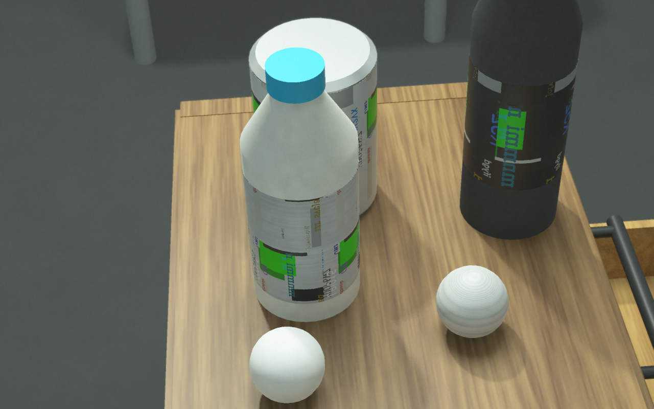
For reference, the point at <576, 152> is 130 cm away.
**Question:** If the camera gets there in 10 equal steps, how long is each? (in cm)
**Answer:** 13 cm

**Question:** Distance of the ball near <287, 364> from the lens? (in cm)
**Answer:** 57 cm

